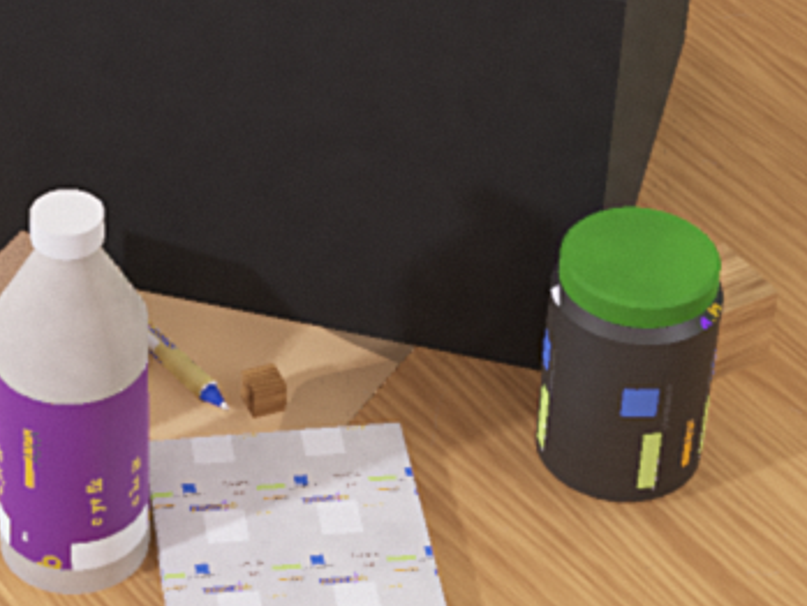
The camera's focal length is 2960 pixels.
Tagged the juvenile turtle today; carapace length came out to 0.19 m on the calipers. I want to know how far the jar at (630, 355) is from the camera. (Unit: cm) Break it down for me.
True size ~ 13.5 cm
Edges: (616, 501), (645, 209)
Apparent size = sqrt((645 - 616)**2 + (501 - 209)**2) = 293 px
Depth = focal length * true size / apparent size = 2960 * 13.5 / 293 = 136.4 cm
